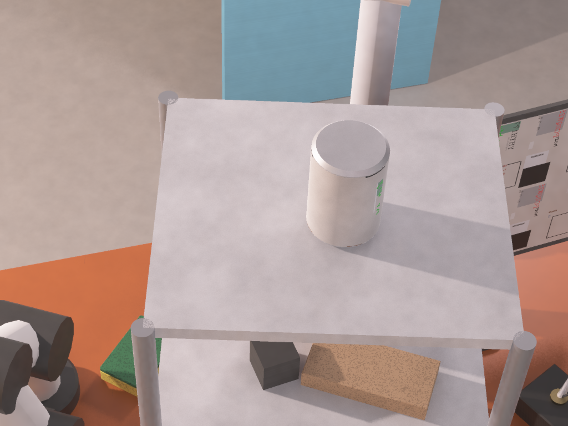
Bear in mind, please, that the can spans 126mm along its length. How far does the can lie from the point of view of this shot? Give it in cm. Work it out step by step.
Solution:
True size = 12.6 cm, as given
Opposite edges: (340, 247), (353, 120)
Size in the image = √((353 − 340)² + (247 − 120)²) = 128 px
Focal length ≈ 1250 px
Depth = focal length × true size ÷ size in the image = 1250 × 12.6 ÷ 128 = 123.0 cm
